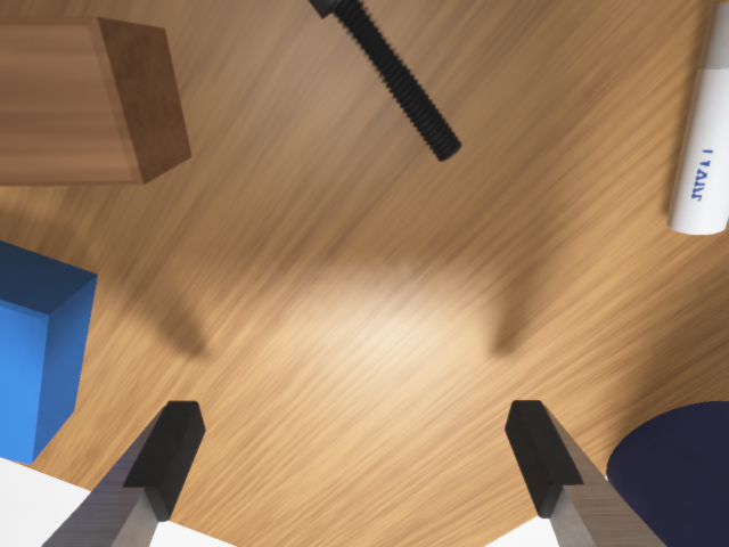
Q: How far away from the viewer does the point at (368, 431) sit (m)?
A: ~0.128 meters
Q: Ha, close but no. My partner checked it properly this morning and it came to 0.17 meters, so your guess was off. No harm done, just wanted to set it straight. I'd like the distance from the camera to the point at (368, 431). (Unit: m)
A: 0.17 meters
